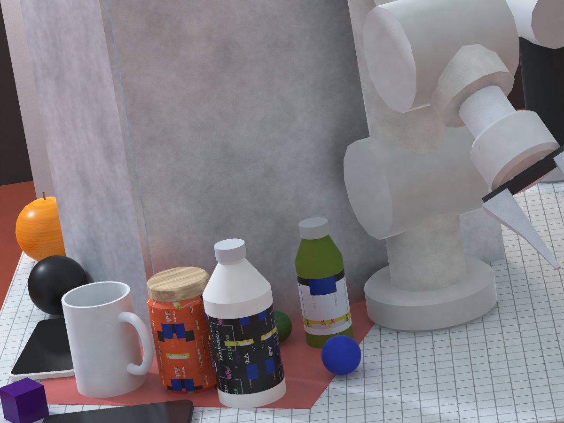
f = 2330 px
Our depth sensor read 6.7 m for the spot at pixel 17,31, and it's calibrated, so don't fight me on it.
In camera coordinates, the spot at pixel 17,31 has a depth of 6.7 m.
